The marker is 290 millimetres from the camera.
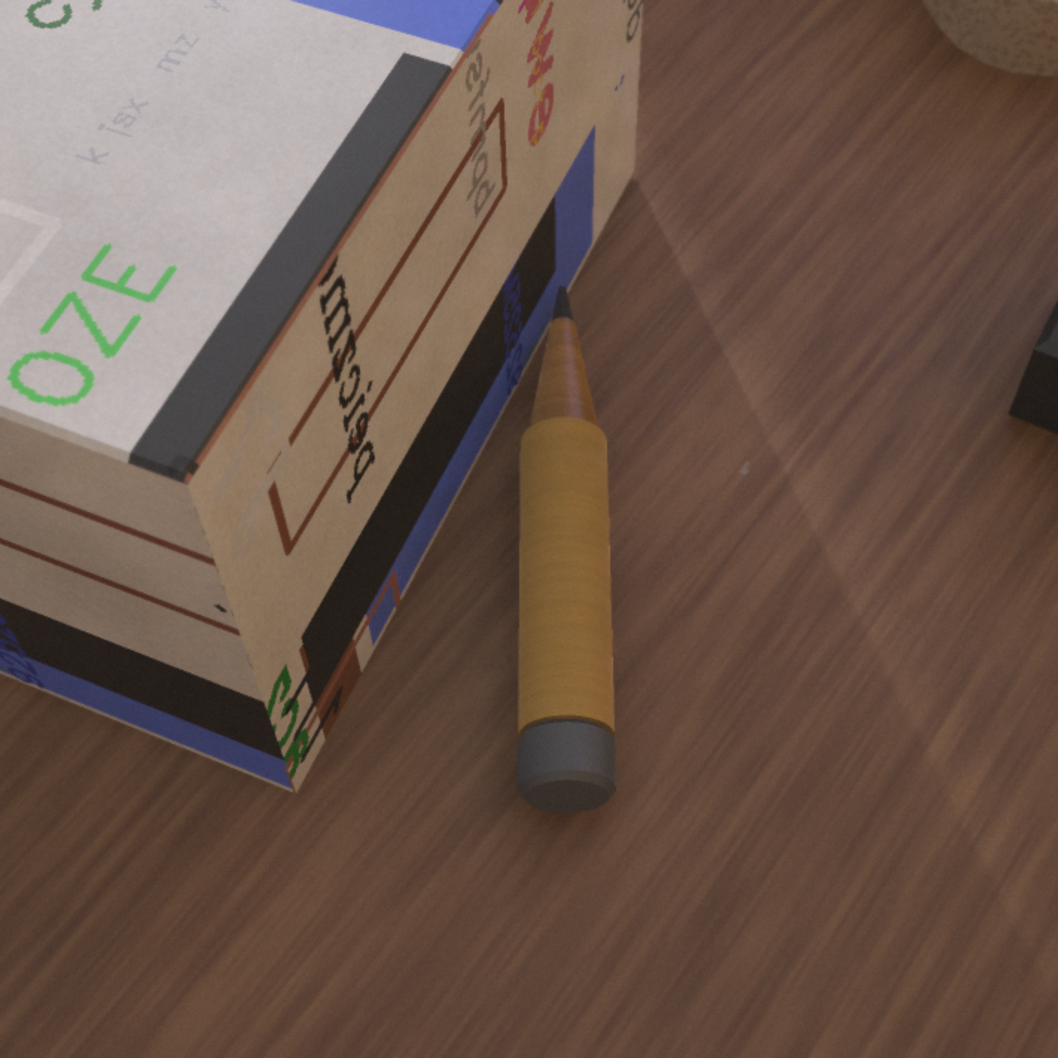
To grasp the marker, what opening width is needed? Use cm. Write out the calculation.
Distance ≈ 29.0 cm (your figure)
Edge pixels: (520, 549), (609, 549)
Apparent span = 609 − 520 = 89 px
Focal length ≈ 1610 px
Actual span = distance × apparent span ÷ focal length = 29.0 × 89 ÷ 1610 = 1.6 cm
